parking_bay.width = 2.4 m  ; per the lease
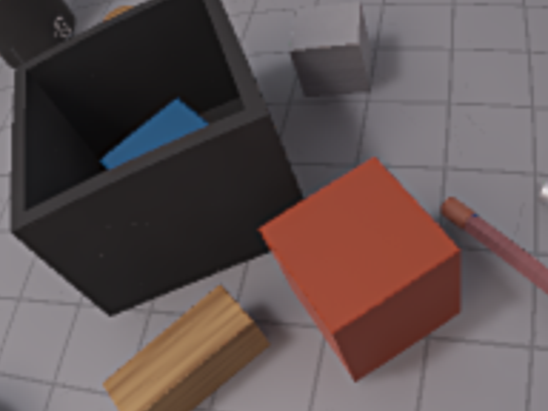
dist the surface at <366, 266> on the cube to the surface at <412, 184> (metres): 0.09
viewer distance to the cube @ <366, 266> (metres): 0.2
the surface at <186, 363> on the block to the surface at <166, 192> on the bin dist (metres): 0.07
